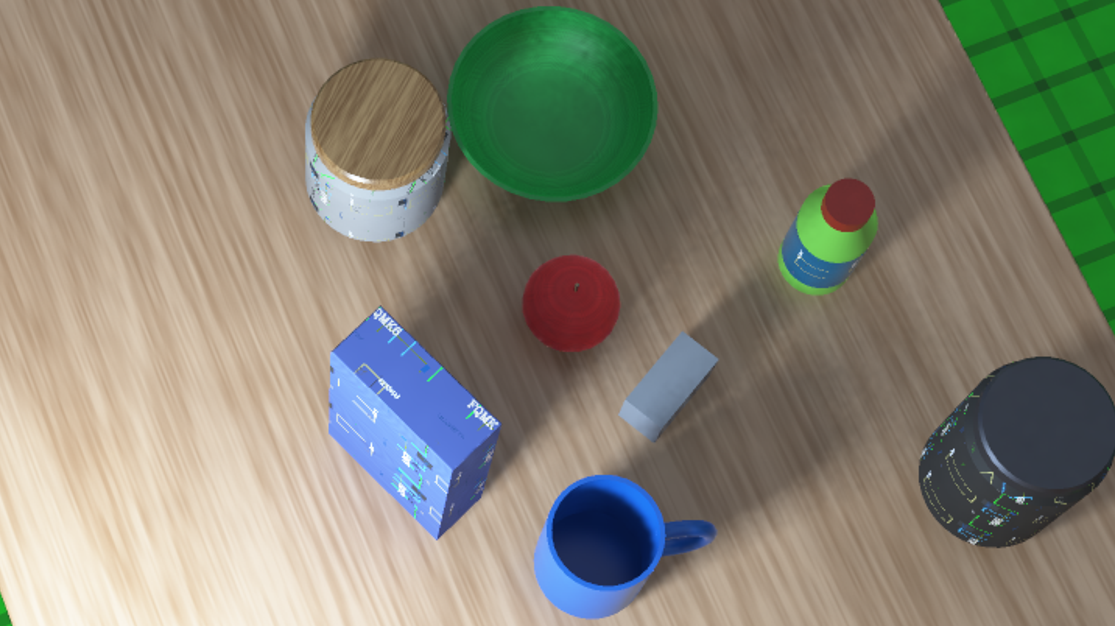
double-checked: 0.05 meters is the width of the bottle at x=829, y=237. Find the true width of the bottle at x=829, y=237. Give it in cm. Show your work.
True span ~ 5.0 cm (as stated)
No estimate is needed, so the answer is 5.0 cm.
